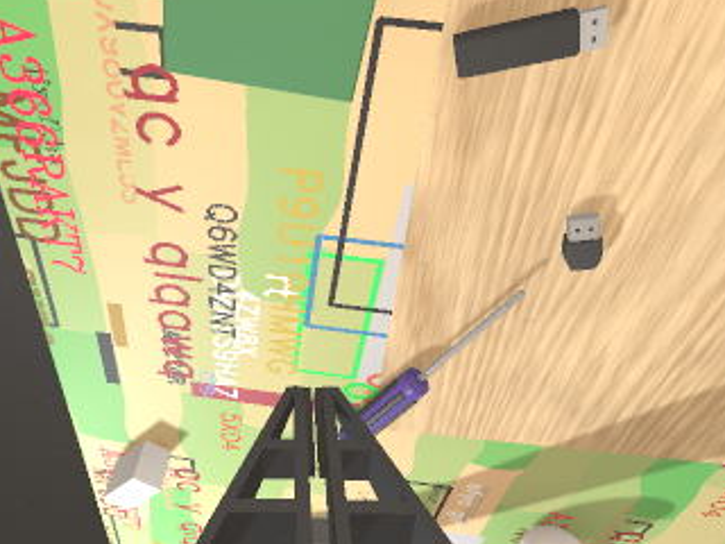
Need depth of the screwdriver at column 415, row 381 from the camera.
approximately 32 centimetres
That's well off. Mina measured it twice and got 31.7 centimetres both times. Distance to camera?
31.7 centimetres
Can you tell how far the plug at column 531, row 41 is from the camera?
approximately 18.1 centimetres
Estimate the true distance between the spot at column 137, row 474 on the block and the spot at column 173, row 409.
approximately 5.6 centimetres
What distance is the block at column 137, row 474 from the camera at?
approximately 38.2 centimetres
